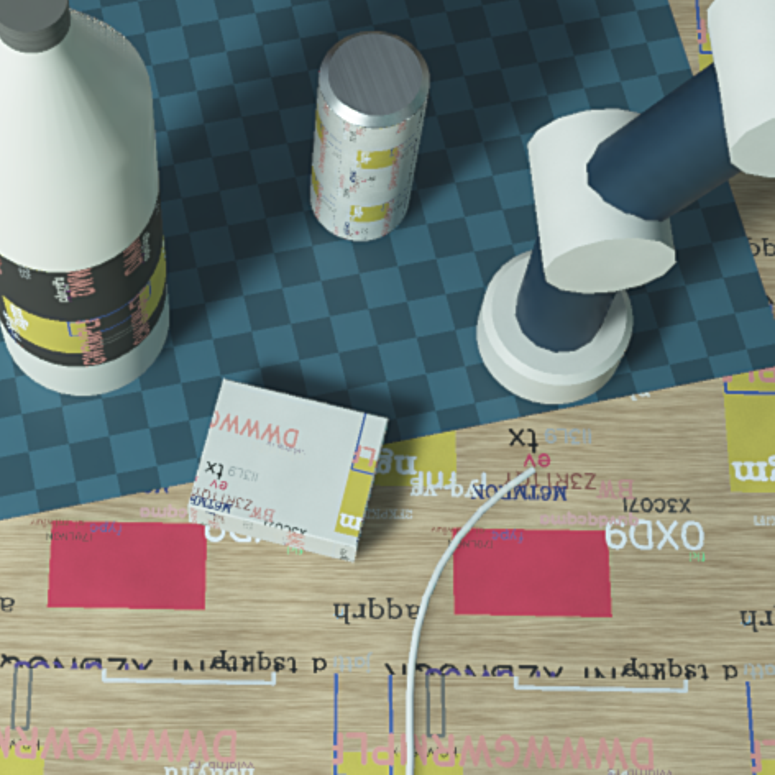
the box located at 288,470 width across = 3.3 inches
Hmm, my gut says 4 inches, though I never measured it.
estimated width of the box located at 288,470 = 3.3 inches
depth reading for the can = 37.6 inches
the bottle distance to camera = 32.3 inches
